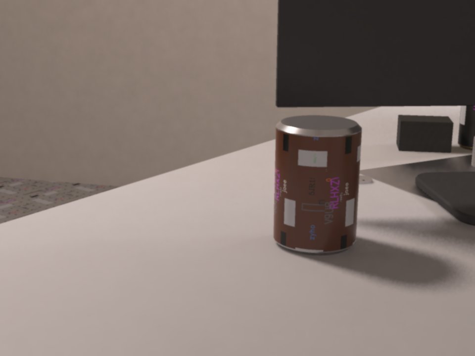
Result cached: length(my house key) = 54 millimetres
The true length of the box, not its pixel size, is 73 millimetres.
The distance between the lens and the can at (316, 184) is 620 millimetres.
